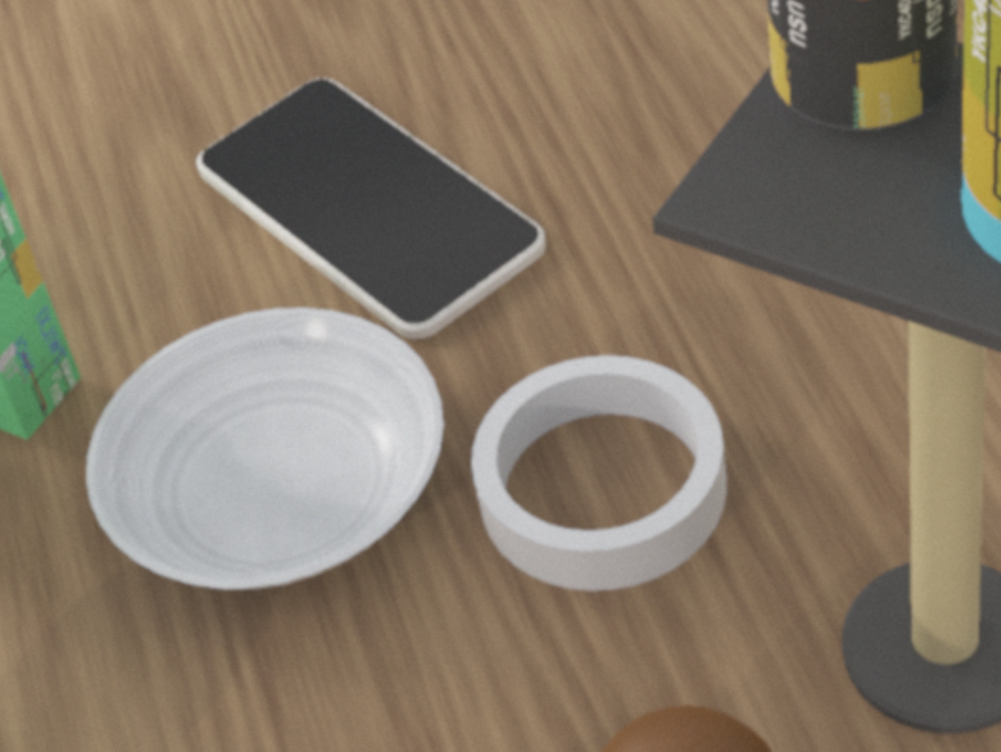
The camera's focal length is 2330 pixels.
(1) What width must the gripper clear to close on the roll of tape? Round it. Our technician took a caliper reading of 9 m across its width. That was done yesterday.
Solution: I think there's been a mix-up: it looks like 9 centimeters, not 9 m.
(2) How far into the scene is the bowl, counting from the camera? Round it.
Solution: Looks like 92 centimeters.
